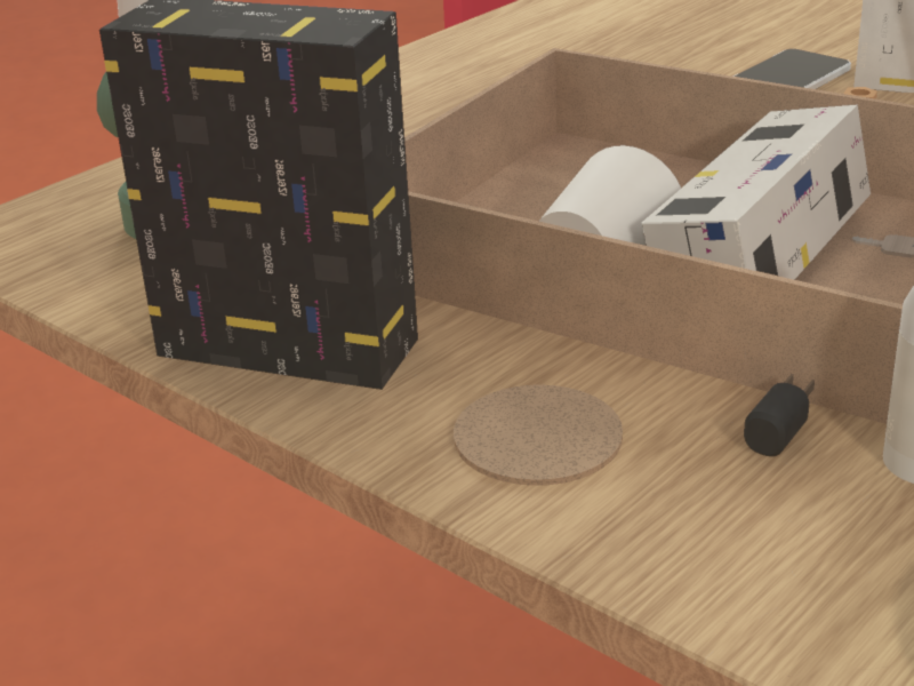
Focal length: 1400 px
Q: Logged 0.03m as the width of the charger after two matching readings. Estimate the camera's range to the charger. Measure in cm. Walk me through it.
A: True size ≈ 3.0 cm (as stated)
Endpoints: (762, 398), (800, 428)
Size in pixels = √((800 - 762)² + (428 - 398)²) = 48 px
Distance from the camera = focal length · true size / size in pixels = 1400 · 3.0 / 48 = 87.5 cm
